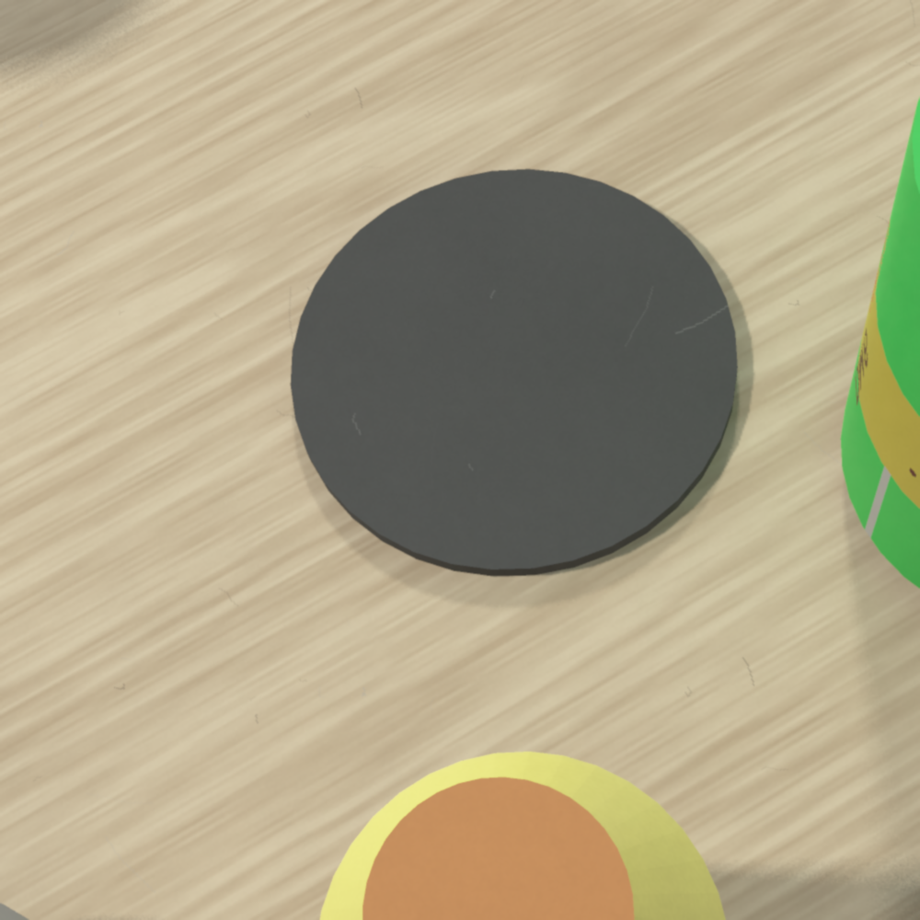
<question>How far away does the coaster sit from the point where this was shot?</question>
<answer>34.2 cm</answer>
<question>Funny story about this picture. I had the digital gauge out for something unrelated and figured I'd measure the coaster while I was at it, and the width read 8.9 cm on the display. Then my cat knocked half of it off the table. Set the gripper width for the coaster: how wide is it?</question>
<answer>8.9 cm</answer>
